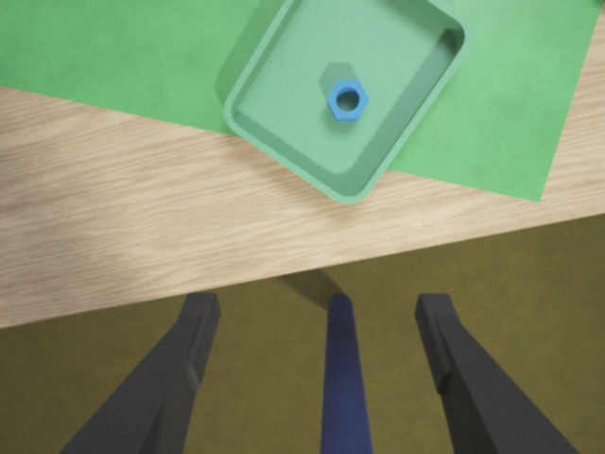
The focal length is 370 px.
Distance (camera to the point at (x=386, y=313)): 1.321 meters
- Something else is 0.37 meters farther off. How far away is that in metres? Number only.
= 1.691
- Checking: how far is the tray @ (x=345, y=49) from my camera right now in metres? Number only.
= 0.328
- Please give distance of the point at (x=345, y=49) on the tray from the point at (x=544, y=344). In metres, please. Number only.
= 1.382
